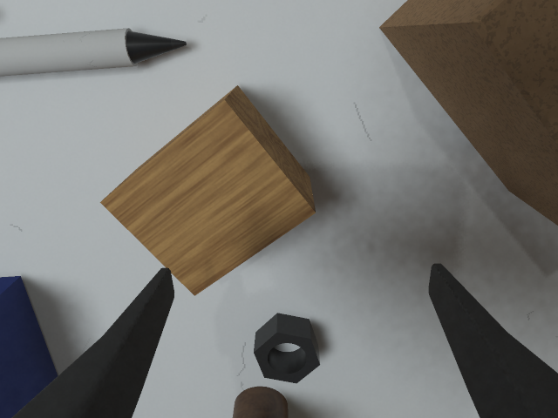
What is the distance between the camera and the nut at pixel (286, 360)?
0.191 m.
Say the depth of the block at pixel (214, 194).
It's about 0.128 m away.
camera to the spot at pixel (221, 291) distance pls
The camera is 0.184 m from the spot at pixel (221, 291).
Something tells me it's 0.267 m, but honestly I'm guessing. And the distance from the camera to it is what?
Somewhere near 0.184 m.
